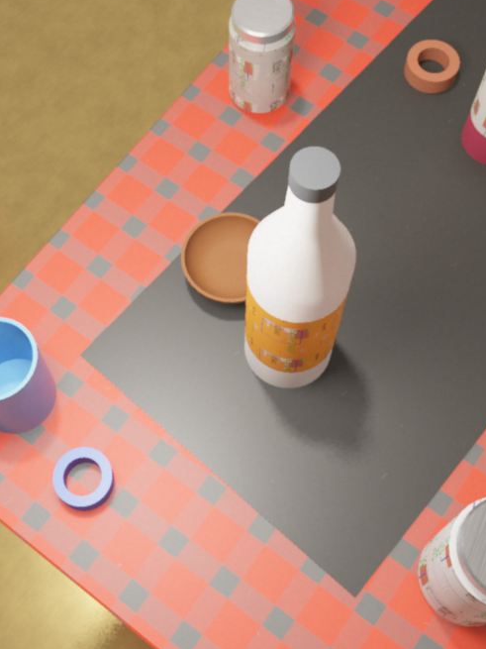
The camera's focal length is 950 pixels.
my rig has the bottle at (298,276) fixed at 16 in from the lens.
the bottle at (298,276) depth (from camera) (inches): 16
